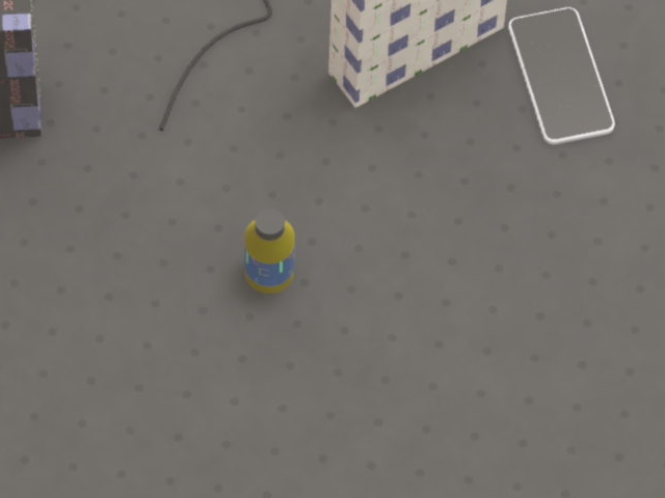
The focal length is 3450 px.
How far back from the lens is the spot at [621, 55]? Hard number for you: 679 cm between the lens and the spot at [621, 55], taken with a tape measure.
679 cm from the camera.
